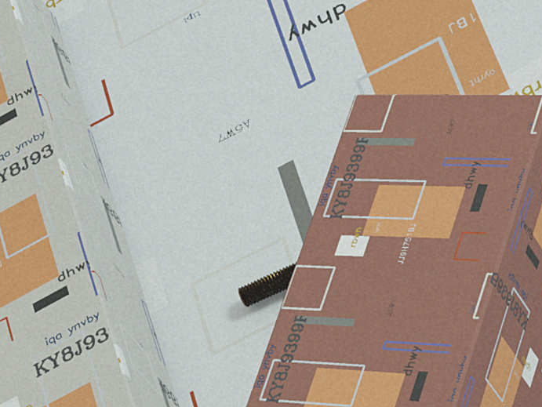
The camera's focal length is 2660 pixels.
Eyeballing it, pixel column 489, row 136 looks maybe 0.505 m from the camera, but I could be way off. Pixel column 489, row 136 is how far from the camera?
0.662 m.

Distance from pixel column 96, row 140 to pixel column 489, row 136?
0.397 m.

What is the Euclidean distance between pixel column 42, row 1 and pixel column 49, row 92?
0.085 m.

